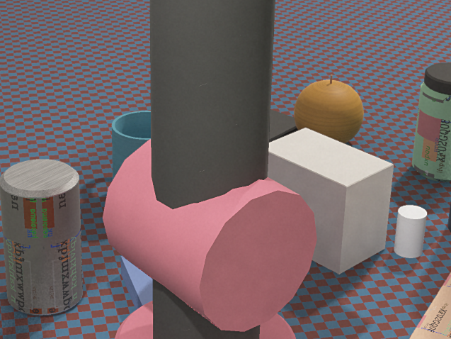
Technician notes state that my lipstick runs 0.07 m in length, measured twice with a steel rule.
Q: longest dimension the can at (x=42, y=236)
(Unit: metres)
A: Roughly 0.133 m.
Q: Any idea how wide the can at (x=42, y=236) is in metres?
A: Roughly 0.065 m.
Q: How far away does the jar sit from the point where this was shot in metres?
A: Roughly 1.131 m.
